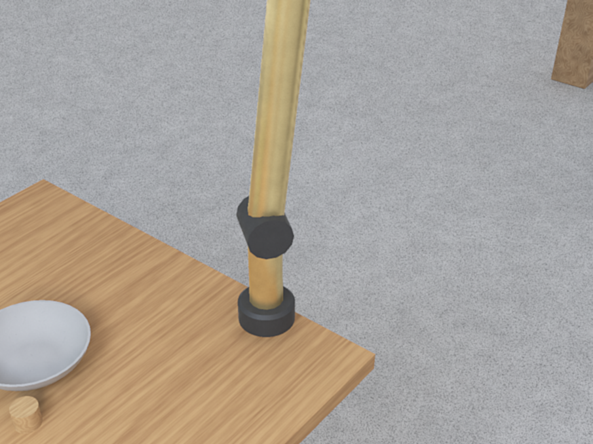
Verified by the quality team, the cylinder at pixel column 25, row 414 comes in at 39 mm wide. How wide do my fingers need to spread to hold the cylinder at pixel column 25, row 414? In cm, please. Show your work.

Real span ≈ 3.9 cm (given)
There's nothing to calculate: the width is 3.9 cm.
